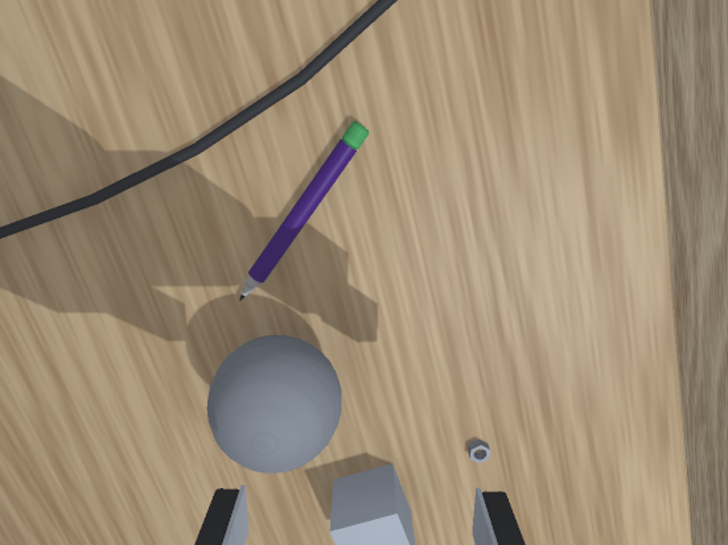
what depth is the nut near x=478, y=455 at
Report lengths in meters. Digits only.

0.254

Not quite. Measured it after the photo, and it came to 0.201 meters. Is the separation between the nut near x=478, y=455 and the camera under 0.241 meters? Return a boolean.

True

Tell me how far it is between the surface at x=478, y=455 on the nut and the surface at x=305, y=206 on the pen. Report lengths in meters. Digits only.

0.123

